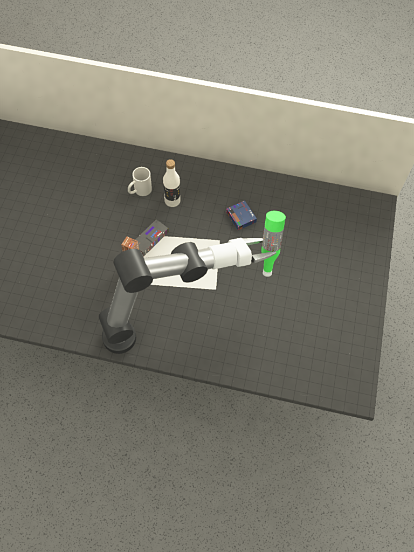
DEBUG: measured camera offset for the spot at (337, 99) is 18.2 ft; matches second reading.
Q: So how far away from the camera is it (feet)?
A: 18.2 ft
